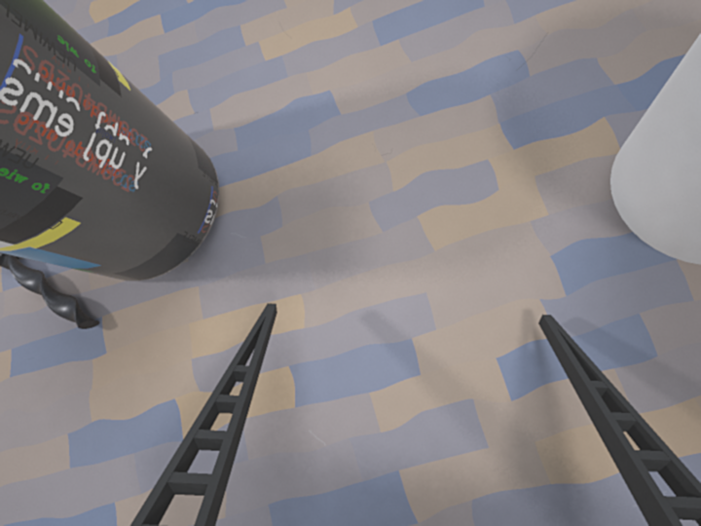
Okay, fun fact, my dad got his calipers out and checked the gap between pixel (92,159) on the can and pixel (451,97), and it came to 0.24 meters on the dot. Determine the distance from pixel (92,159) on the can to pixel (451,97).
0.24 meters

